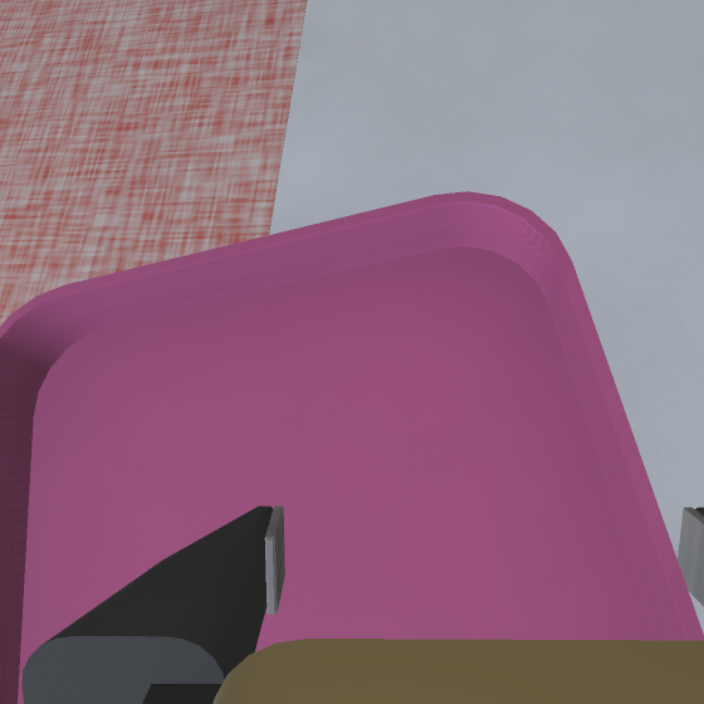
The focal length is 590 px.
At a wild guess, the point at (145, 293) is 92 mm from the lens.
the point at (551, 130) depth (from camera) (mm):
204
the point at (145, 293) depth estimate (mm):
188
